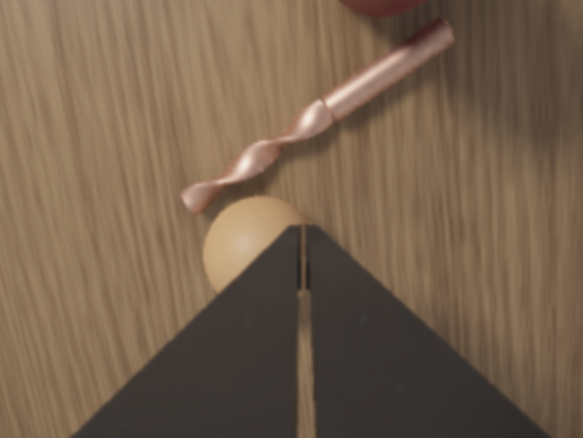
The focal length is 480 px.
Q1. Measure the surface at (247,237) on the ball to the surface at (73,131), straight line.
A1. approx. 0.086 meters

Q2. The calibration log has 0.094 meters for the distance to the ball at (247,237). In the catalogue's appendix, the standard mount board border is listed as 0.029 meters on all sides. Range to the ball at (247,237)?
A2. 0.094 meters

